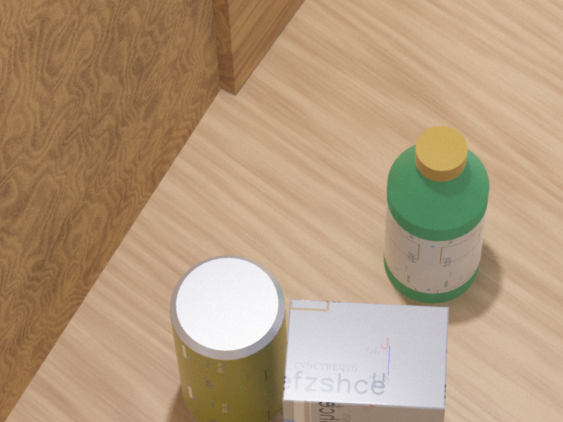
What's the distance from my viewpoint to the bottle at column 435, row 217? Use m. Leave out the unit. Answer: 1.275
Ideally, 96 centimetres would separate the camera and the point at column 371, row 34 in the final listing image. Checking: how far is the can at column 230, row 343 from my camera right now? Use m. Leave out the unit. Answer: 1.225
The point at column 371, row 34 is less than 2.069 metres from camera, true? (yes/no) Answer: yes
